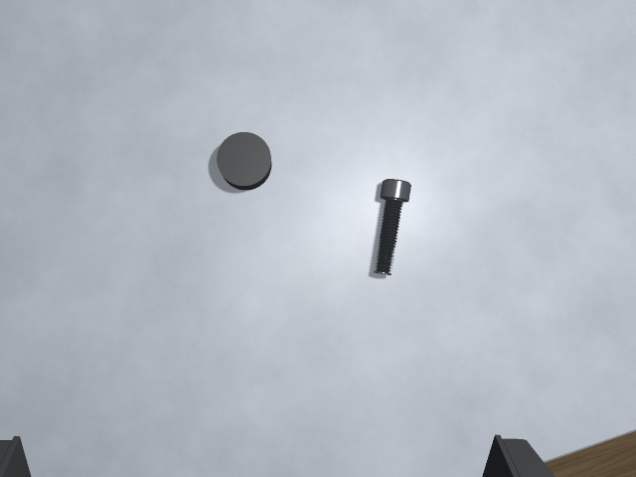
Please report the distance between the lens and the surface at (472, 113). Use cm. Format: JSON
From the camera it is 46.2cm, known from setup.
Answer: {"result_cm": 46.2}
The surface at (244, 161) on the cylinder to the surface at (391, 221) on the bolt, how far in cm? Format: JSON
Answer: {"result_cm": 11.9}
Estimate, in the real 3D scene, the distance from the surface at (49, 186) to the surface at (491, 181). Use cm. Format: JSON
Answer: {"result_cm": 34.7}
